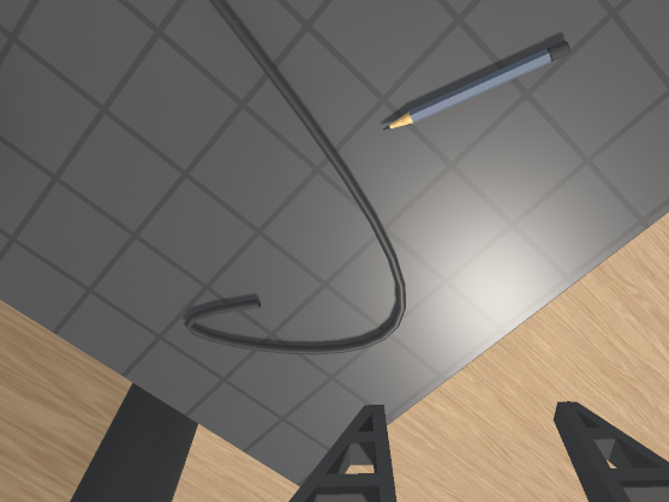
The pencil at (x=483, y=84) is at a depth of 302 mm.
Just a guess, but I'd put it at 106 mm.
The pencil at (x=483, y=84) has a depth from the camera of 302 mm.
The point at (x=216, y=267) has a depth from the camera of 368 mm.
